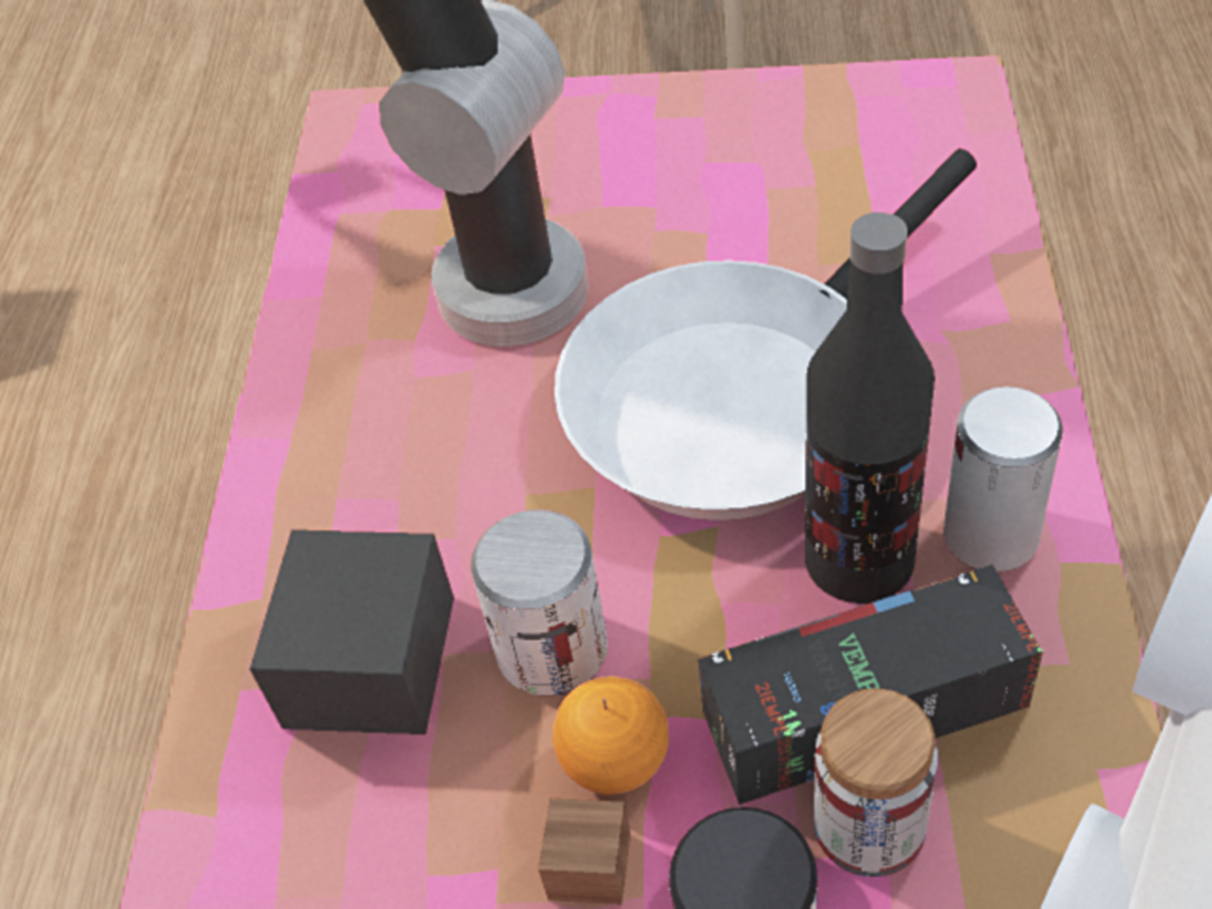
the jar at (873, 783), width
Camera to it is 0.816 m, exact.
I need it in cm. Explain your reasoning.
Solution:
Depth ≈ 81.6 cm (as stated)
Edges: (815, 783), (932, 783)
Size in the image = 932 - 815 = 117 px
Focal length ≈ 1490 px
Real size = depth * size in the image / focal length = 81.6 * 117 / 1490 = 6.4 cm
